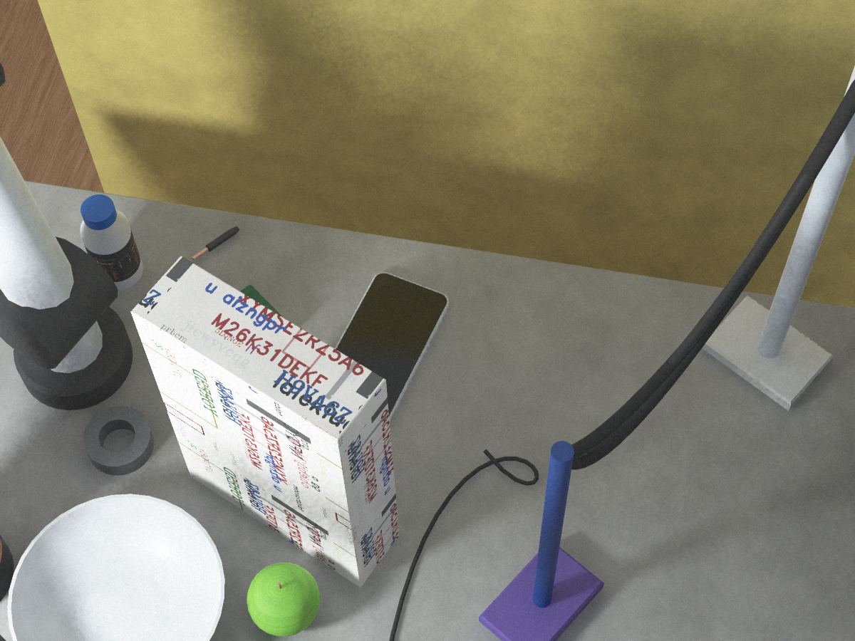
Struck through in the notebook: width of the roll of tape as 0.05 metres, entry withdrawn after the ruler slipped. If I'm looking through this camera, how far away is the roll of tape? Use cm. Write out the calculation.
Physical span ≈ 5.8 cm
Edges: (87, 453), (150, 428)
Span in the image = √((150 - 87)² + (453 - 428)²) = 68 px
Focal length ≈ 1530 px
Depth = focal length · physical span / span in the image = 1530 · 5.8 / 68 = 130.5 cm
